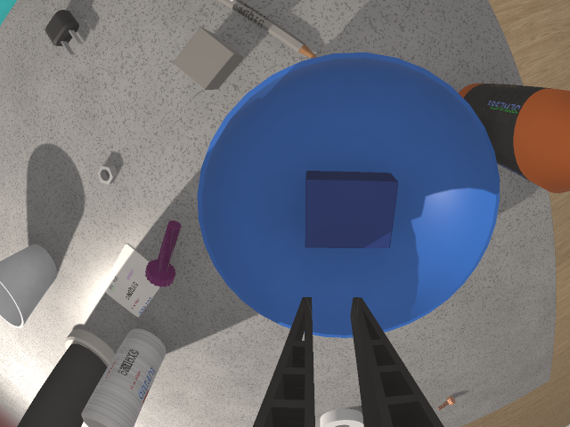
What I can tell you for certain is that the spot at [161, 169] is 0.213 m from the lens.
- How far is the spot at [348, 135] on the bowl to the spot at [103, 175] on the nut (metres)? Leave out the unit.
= 0.189
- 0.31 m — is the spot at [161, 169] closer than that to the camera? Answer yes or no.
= Yes.
